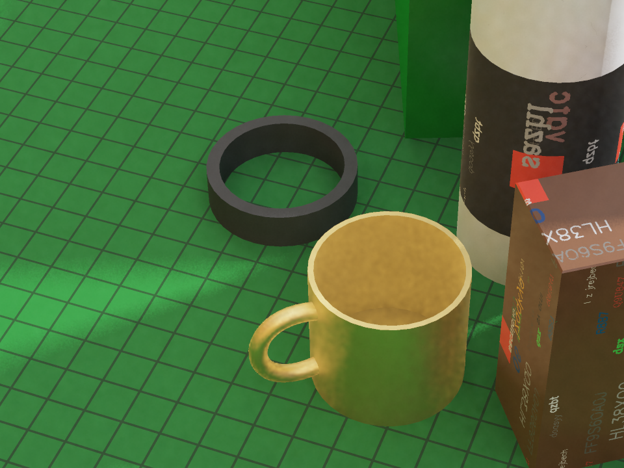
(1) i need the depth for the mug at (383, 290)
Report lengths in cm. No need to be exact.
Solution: 89 centimetres
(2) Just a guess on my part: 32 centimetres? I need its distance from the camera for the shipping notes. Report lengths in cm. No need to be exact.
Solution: 89 centimetres
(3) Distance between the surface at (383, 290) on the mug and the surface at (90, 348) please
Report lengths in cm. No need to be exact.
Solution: 17 centimetres
